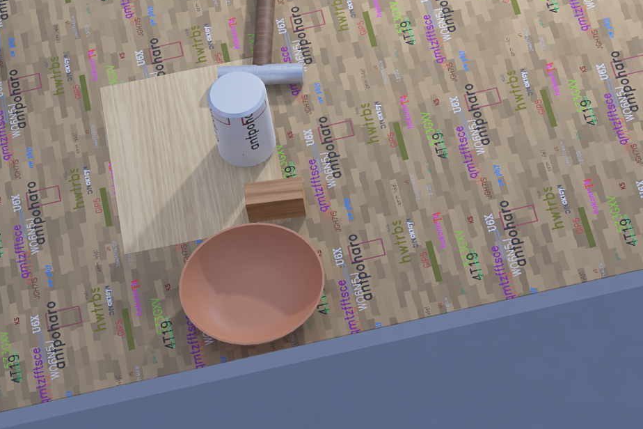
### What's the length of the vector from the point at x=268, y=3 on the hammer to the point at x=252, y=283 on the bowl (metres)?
The direct distance between the point at x=268, y=3 on the hammer and the point at x=252, y=283 on the bowl works out to 0.43 metres.

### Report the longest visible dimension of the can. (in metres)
The overall length of the can works out to 0.12 metres.

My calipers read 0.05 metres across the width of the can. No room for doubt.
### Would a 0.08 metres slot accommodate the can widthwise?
Yes.

